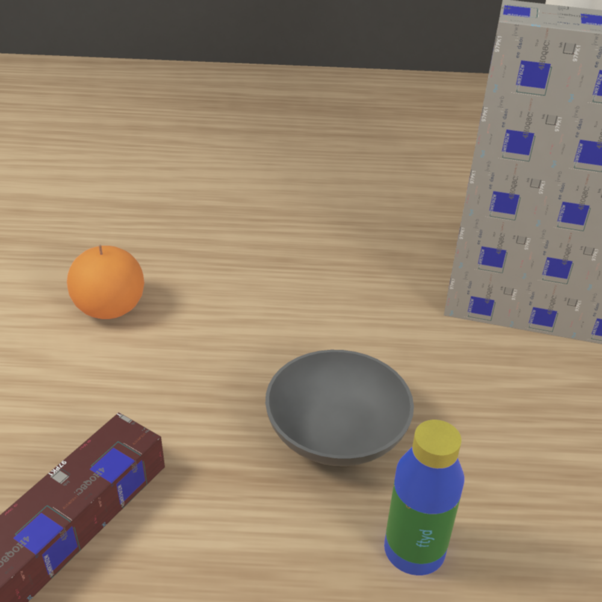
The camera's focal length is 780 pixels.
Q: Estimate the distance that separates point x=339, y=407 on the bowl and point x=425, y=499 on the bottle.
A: 18.4 centimetres
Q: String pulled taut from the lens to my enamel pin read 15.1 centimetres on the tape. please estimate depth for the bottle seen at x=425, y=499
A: 51.1 centimetres
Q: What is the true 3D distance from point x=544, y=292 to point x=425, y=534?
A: 30.6 centimetres
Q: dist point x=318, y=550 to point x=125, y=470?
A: 15.5 centimetres
